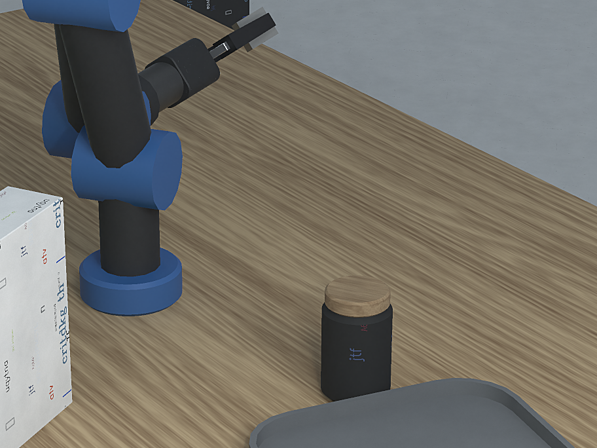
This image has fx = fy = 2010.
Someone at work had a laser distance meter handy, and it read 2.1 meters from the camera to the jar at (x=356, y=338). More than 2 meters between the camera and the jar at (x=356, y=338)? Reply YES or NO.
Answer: YES
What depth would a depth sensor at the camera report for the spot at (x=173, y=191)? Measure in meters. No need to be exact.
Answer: That's 2.3 meters.
